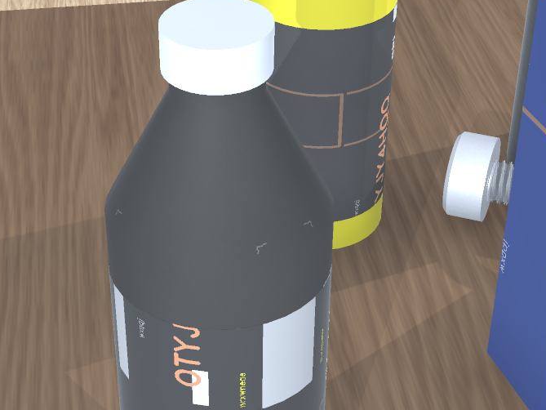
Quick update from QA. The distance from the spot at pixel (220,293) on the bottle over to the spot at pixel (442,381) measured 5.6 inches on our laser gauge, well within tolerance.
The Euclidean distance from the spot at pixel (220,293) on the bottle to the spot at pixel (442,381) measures 5.6 inches.
